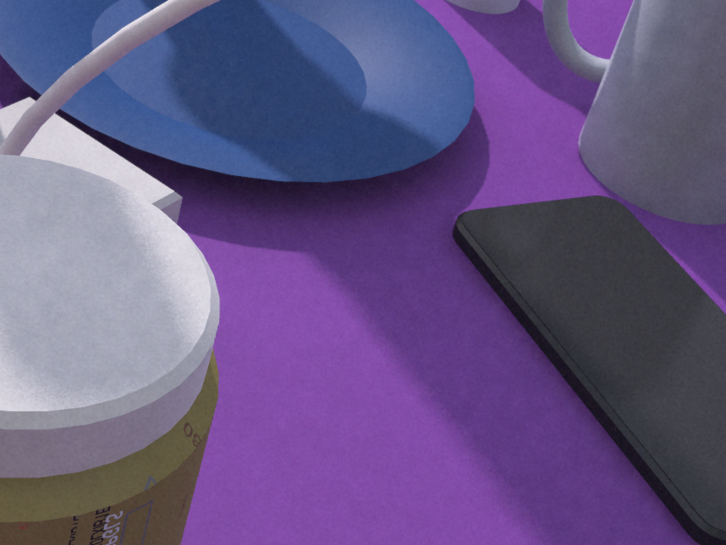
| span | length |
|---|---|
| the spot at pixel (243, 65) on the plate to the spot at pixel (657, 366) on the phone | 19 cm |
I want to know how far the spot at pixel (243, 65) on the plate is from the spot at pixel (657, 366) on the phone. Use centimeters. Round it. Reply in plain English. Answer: Using the given value, 19 cm.
